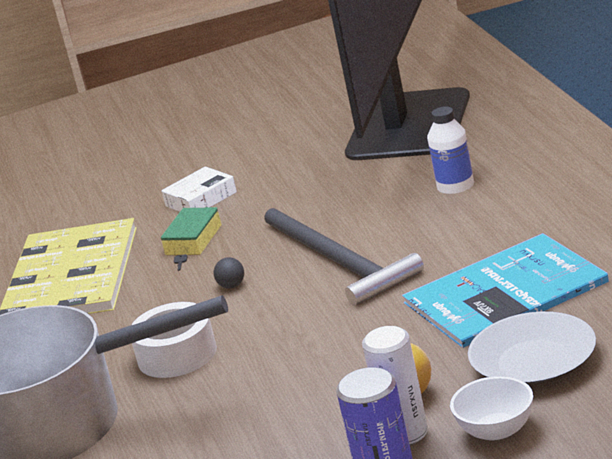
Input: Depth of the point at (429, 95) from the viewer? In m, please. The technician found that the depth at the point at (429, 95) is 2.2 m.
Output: 2.2
